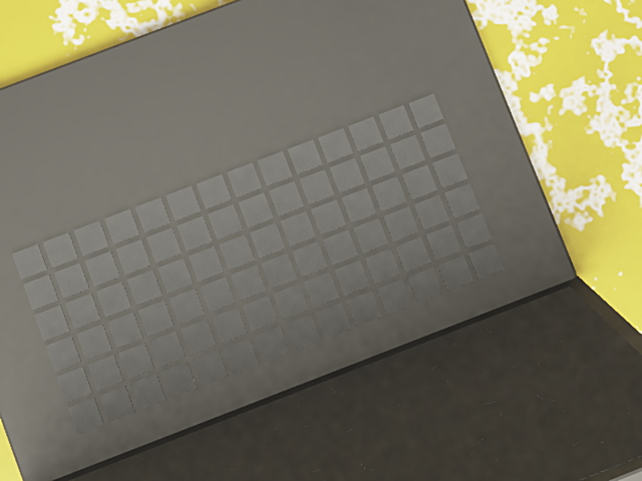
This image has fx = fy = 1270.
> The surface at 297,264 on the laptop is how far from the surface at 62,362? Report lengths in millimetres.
That's roughly 146mm.
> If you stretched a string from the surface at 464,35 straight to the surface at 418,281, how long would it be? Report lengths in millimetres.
About 148mm, straight-line.
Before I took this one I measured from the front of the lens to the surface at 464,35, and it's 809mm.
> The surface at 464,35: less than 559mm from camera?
no
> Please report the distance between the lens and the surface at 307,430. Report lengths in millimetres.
It's 726mm away.
